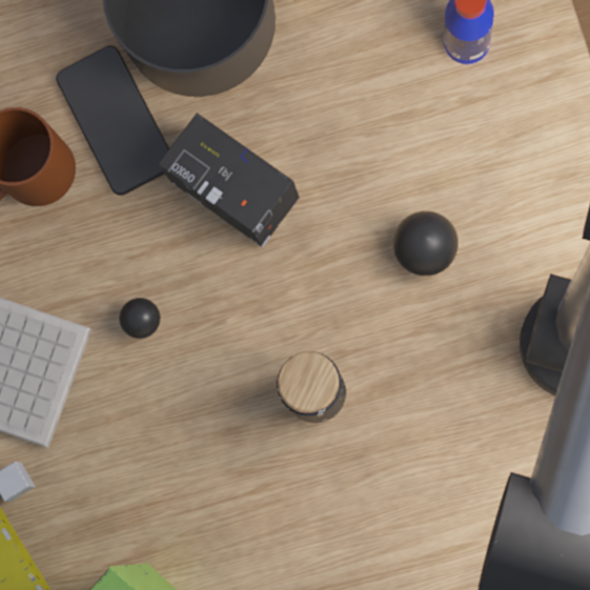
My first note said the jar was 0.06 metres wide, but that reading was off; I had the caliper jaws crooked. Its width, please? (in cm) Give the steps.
Distance from the camera ≈ 145.1 cm
Endpoints: (289, 409), (334, 364)
Span in the image = √((334 − 289)² + (409 − 364)²) = 64 px
Focal length ≈ 1530 px
True span = distance from the camera × span in the image / focal length = 145.1 × 64 / 1530 = 6.1 cm
